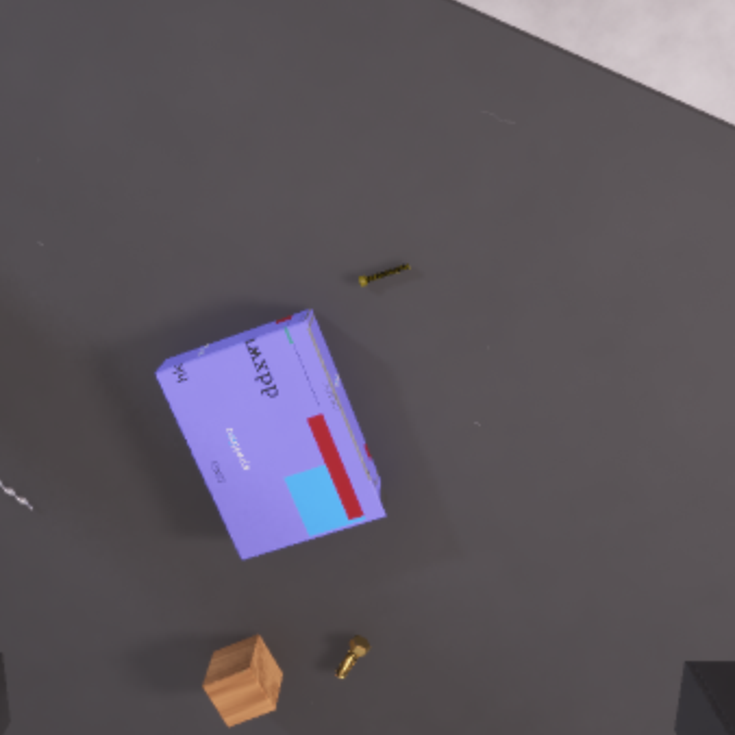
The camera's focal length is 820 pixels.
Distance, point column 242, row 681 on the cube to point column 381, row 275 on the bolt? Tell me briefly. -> About 8.3 in apart.
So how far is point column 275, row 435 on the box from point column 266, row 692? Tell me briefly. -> Looks like 5.3 in.
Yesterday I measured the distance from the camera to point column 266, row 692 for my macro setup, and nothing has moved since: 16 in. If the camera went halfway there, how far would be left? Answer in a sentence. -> That would be 8 in.
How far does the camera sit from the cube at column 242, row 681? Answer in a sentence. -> The depth is 15.9 in.
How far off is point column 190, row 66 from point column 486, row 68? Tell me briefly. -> Straight line: 4.8 in.
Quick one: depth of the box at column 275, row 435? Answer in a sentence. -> It's 14.4 in away.
